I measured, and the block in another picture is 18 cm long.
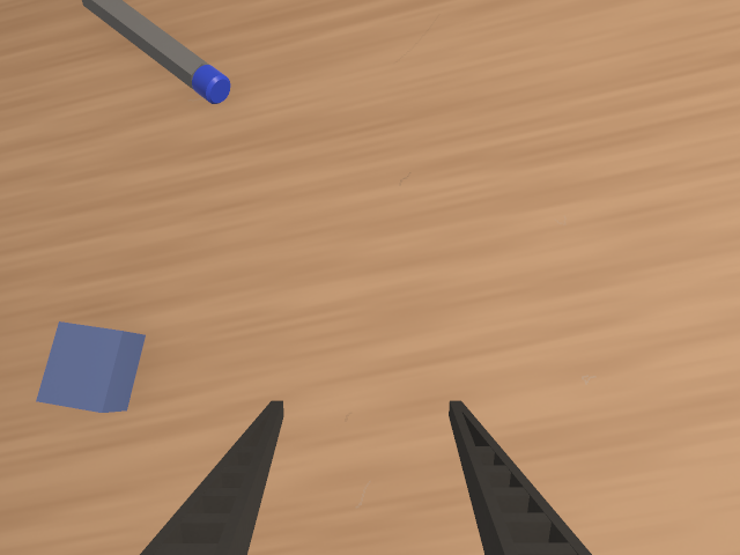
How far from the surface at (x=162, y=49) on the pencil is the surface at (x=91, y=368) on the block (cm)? 11 cm
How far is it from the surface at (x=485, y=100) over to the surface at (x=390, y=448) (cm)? 12 cm
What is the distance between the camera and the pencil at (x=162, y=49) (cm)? 16 cm
